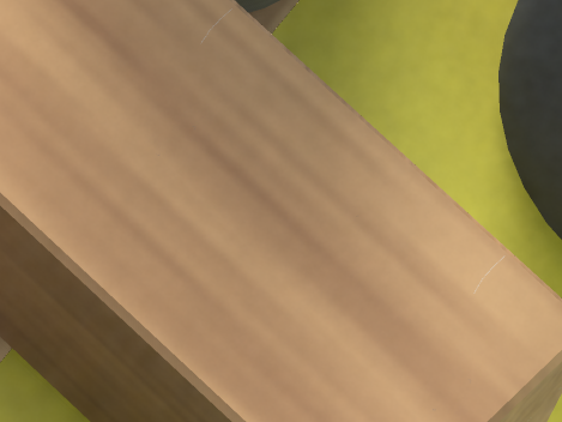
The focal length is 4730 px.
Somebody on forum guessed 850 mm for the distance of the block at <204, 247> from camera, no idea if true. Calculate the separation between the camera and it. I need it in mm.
659

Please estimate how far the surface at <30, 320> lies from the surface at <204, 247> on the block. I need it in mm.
33

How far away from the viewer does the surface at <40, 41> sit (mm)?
669

